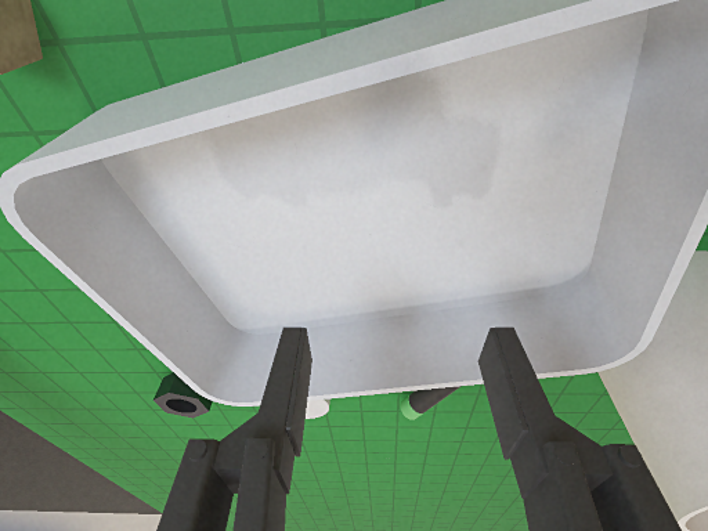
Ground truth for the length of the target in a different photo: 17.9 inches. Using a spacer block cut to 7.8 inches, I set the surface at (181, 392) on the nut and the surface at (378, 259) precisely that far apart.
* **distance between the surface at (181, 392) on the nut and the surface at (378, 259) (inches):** 7.8
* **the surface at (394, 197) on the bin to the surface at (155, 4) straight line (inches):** 4.6
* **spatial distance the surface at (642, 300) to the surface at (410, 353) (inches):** 4.4
